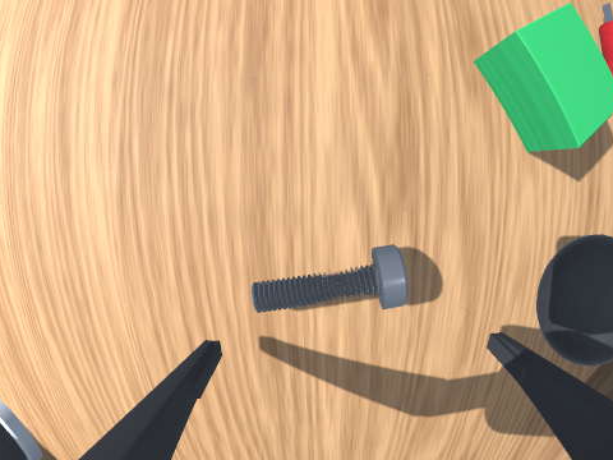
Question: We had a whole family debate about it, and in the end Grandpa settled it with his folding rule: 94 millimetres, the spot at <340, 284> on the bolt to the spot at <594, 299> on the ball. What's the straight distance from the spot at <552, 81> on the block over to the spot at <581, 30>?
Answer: 35 millimetres

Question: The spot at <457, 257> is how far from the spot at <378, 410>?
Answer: 84 millimetres

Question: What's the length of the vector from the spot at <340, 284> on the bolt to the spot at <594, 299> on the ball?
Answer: 94 millimetres

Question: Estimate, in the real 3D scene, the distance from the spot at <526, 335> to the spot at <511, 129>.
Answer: 101 millimetres

